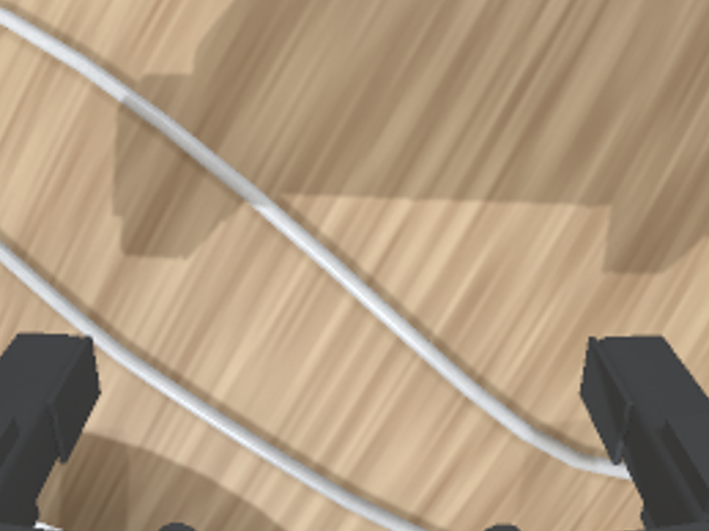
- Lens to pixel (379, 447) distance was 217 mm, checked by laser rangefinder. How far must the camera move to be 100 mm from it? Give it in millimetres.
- 117 mm
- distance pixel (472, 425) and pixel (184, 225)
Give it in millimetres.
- ~98 mm
